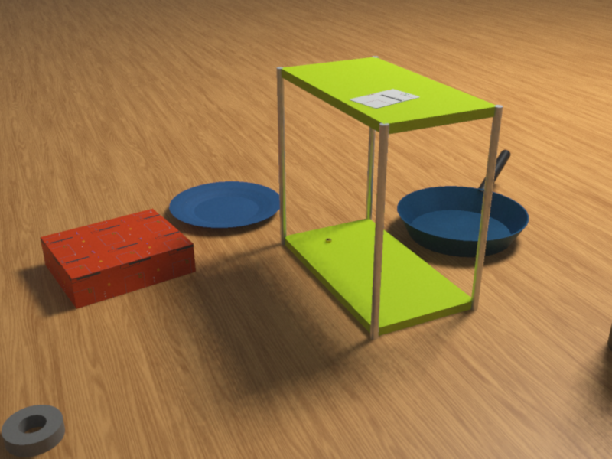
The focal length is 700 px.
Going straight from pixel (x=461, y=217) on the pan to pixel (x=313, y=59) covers 1.402 m.
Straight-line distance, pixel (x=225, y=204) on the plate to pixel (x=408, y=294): 0.488 m.
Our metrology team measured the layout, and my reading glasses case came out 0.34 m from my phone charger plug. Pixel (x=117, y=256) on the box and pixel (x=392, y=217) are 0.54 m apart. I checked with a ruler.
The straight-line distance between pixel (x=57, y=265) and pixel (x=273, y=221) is 0.419 m.
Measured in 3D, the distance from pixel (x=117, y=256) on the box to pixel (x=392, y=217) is 0.54 m.
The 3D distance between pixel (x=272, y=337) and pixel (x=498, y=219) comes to 0.566 m.
